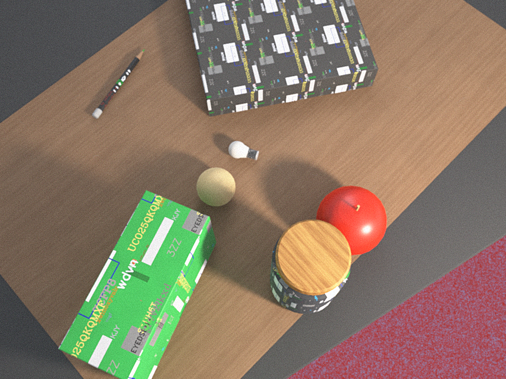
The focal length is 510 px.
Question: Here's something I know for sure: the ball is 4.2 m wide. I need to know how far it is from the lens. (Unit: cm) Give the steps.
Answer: 4.2 m can't be right, so I'll go by the picture.
Physical size ≈ 4.2 cm
Endpoints: (202, 200), (229, 173)
Size in the image = √((229 - 202)² + (200 - 173)²) = 38 px
Distance from the camera = focal length · physical size / size in the image = 510 · 4.2 / 38 = 56.4 cm
